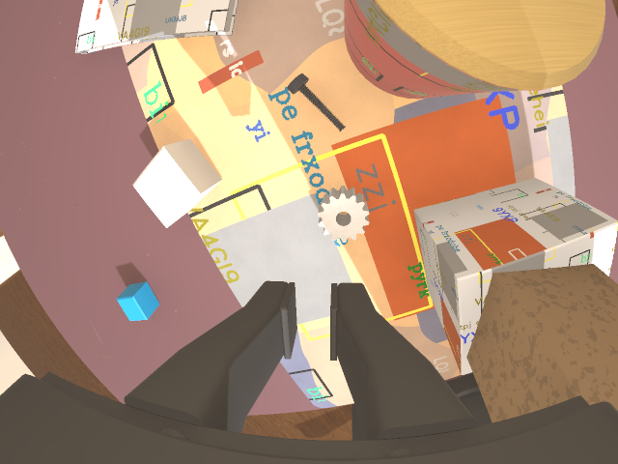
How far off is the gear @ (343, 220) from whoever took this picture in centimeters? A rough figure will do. 17
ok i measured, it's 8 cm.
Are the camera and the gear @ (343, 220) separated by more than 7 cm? yep
